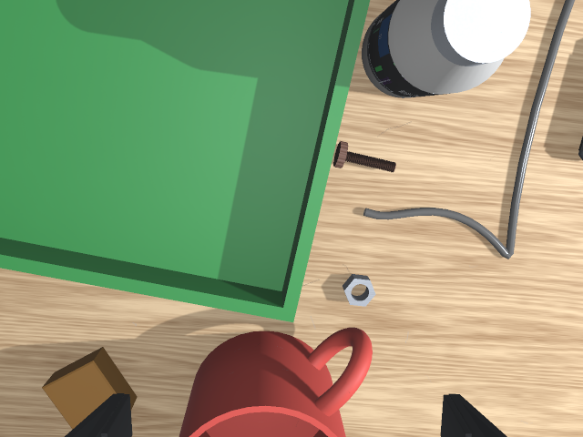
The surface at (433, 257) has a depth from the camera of 11.3 inches.
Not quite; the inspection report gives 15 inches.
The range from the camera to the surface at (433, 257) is 15 inches.
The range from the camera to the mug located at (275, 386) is 12.2 inches.
